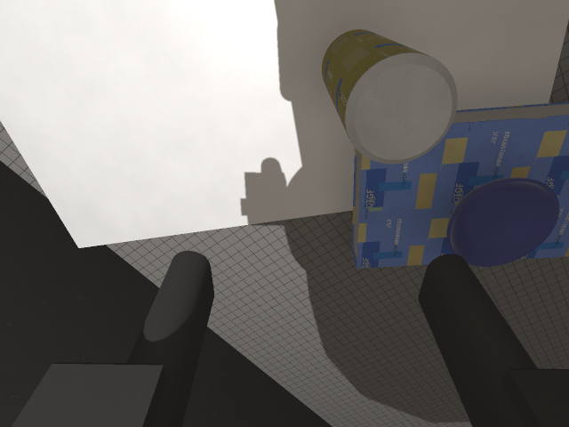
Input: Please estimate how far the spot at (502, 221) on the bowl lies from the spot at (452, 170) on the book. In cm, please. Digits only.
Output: 7.4
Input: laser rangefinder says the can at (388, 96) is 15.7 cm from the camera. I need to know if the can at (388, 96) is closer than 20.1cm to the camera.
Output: Yes.
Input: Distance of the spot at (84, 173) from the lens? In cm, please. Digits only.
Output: 32.6
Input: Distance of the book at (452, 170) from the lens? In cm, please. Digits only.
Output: 28.8
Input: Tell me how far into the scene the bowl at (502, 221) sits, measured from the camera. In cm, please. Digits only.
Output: 31.1
